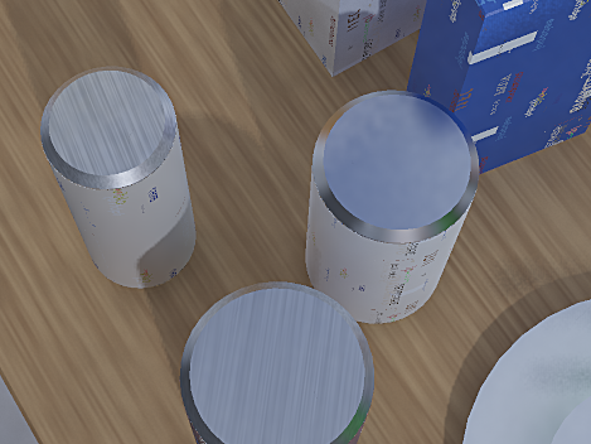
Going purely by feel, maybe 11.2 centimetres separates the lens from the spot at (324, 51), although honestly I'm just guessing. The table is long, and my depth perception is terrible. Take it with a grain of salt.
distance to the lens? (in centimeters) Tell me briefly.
The camera is 60.2 centimetres from the spot at (324, 51).
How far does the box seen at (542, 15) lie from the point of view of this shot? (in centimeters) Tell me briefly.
I'd say 44.8 centimetres.
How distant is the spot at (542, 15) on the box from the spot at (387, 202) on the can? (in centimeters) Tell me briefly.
Looks like 9.2 centimetres.
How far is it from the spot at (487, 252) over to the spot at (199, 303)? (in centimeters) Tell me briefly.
That's roughly 14.3 centimetres.
